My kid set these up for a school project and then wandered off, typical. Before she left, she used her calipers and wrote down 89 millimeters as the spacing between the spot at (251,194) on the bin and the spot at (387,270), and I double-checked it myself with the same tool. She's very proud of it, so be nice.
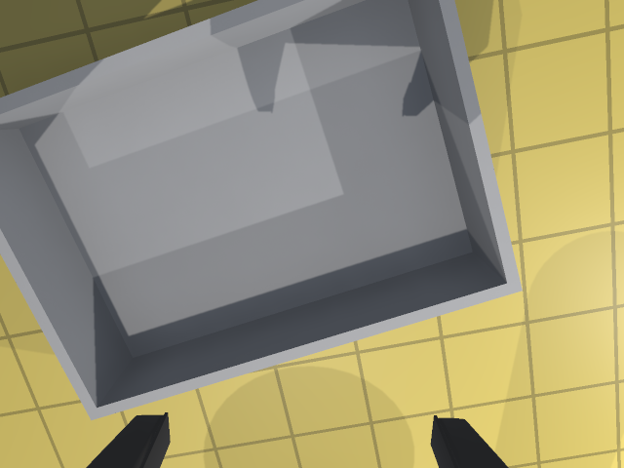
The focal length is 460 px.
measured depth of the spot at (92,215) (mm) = 255
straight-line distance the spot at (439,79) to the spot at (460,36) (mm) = 32
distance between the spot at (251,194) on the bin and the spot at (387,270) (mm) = 89
